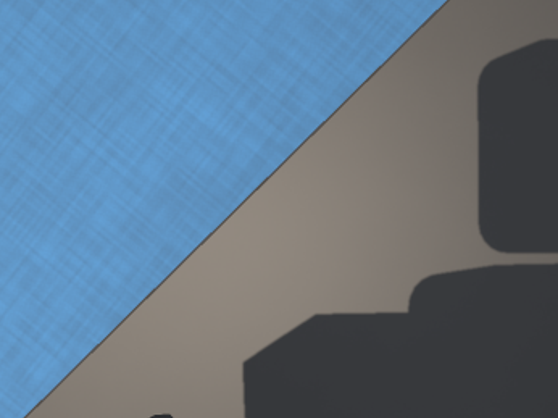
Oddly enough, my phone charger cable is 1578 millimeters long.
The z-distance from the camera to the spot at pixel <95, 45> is 228 millimeters.
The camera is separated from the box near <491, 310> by 120 millimeters.
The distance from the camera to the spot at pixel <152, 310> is 139 millimeters.
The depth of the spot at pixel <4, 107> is 236 millimeters.
